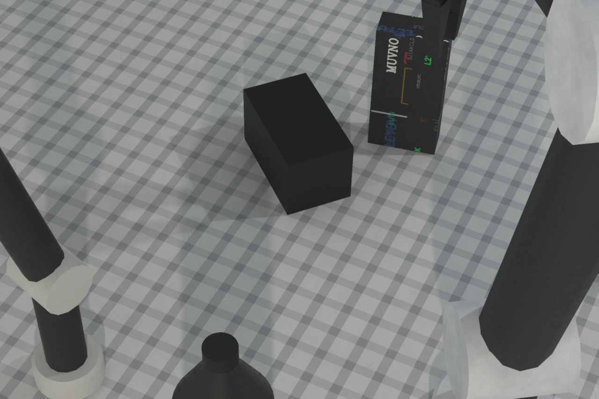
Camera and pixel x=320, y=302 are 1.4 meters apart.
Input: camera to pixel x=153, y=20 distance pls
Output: 1.749 meters
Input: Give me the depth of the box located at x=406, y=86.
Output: 1.498 meters
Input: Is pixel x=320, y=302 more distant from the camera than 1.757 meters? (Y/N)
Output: N
